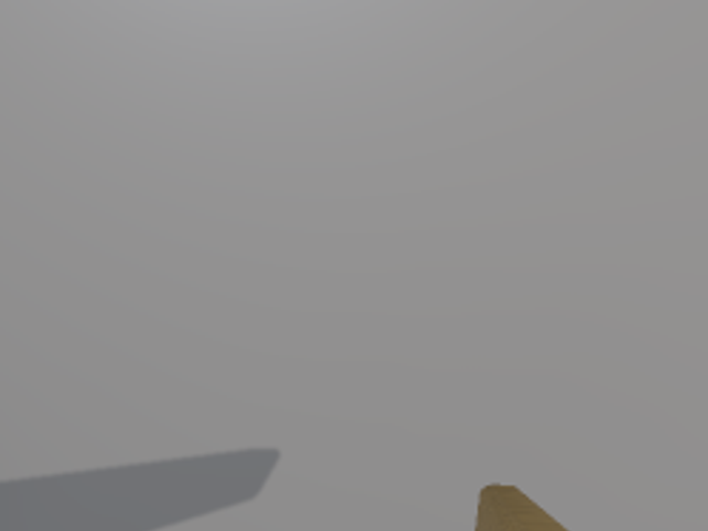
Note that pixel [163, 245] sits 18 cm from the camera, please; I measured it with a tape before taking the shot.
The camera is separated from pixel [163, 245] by 18 cm.
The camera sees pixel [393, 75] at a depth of 16 cm.
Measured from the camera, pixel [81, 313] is 19 cm away.
